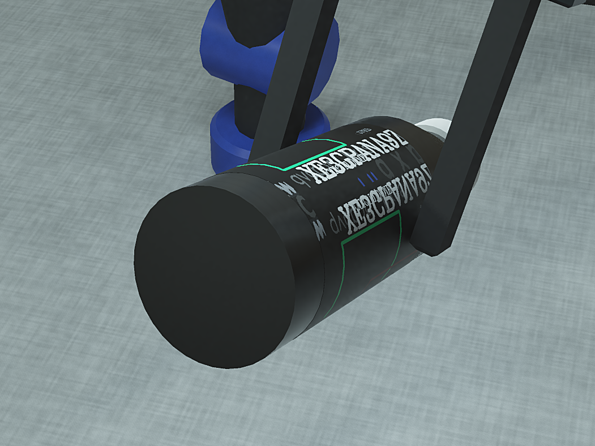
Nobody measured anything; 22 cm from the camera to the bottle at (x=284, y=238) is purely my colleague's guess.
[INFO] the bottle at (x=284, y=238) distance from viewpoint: 28.9 cm
